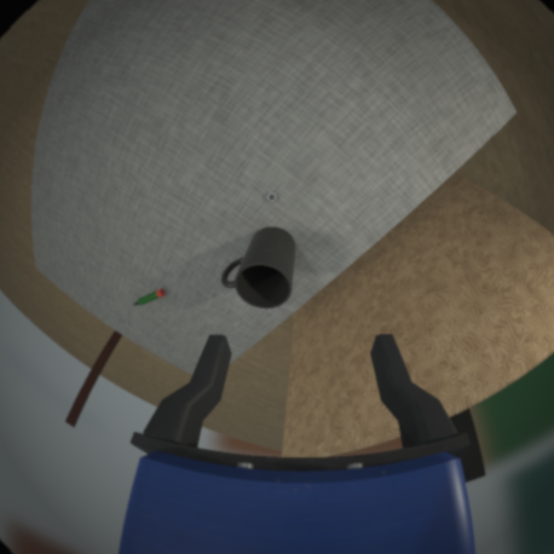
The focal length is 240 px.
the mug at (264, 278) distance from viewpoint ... 37.4 cm
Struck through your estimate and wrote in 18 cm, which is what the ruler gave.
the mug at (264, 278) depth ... 18 cm
